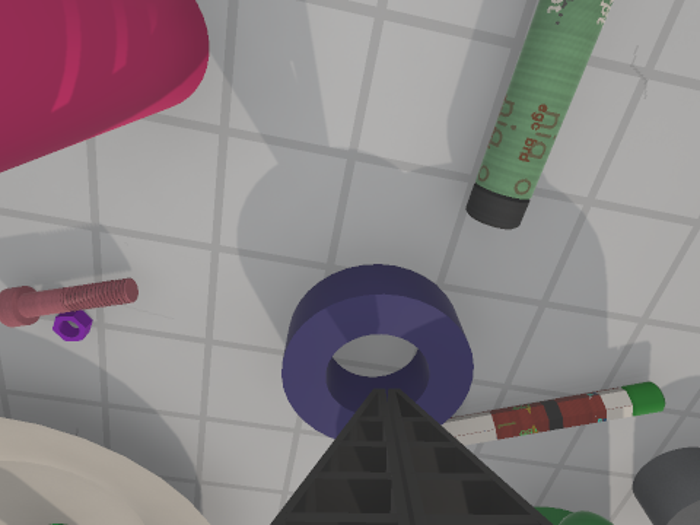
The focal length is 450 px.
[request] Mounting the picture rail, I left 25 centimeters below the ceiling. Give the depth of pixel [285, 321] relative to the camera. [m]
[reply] 0.152 meters
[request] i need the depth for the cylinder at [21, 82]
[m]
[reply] 0.049 meters
